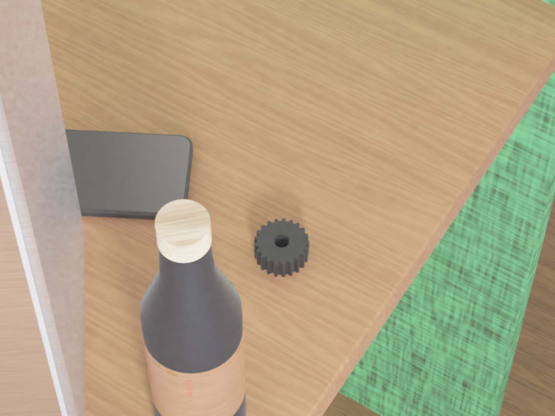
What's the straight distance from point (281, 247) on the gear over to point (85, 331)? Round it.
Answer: Roughly 15 cm.
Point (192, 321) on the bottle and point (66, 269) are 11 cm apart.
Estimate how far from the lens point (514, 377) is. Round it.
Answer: Roughly 190 cm.
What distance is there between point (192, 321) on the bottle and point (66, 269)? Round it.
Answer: 11 cm.
